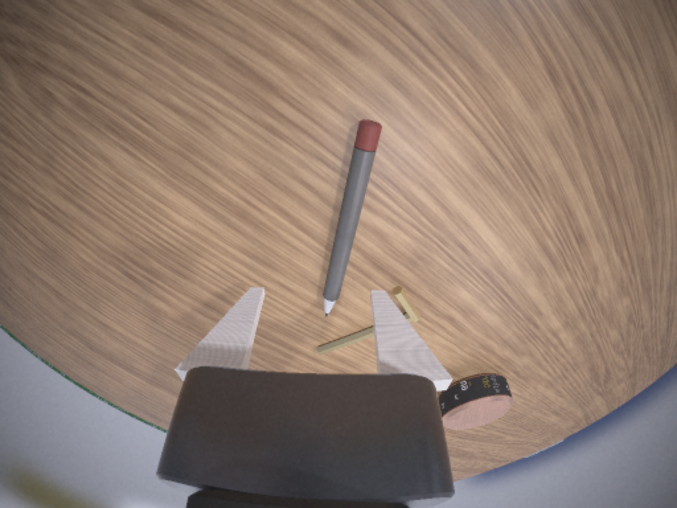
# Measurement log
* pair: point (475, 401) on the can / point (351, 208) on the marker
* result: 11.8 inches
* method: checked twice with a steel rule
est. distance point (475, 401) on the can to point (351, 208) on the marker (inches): 11.8
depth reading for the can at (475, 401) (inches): 12.8
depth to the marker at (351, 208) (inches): 7.8
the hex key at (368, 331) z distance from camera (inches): 11.3
